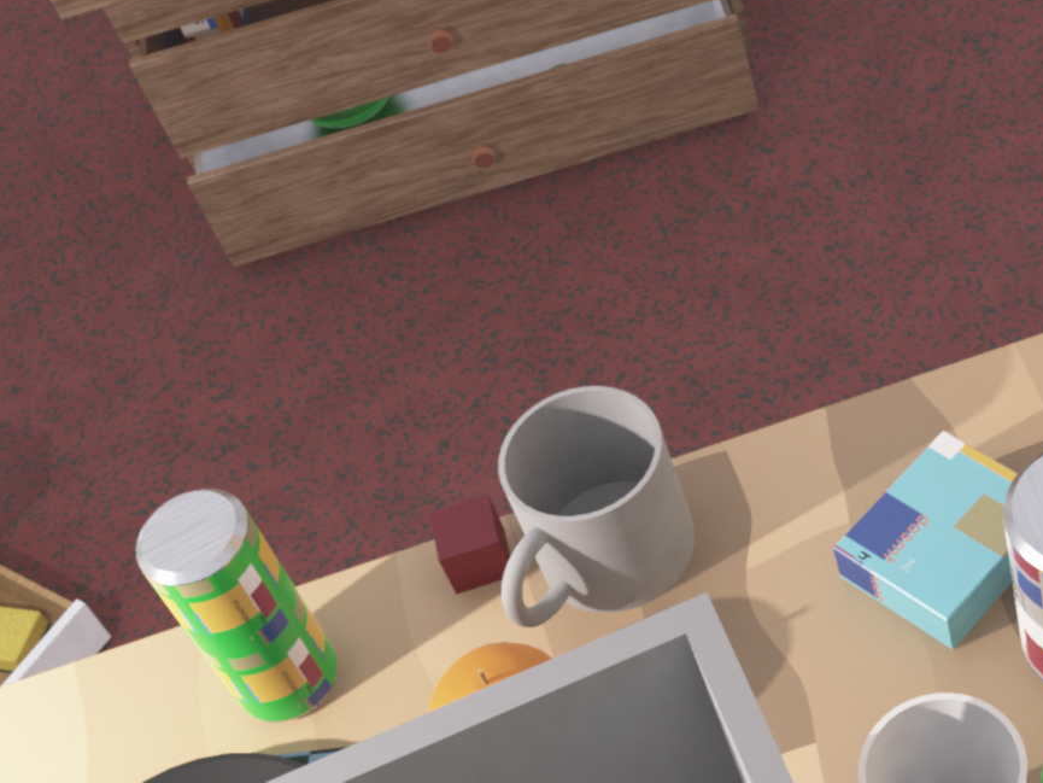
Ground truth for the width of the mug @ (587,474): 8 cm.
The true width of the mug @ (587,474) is 8 cm.
